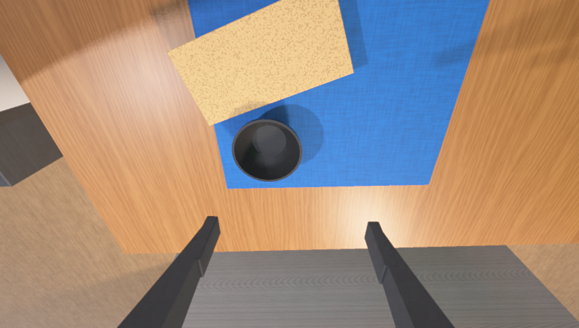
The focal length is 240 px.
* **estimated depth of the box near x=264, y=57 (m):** 0.249
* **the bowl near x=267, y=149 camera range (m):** 0.33
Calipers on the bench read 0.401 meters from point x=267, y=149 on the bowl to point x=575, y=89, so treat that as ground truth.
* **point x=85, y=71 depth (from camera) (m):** 0.295
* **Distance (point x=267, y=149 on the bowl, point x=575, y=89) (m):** 0.401
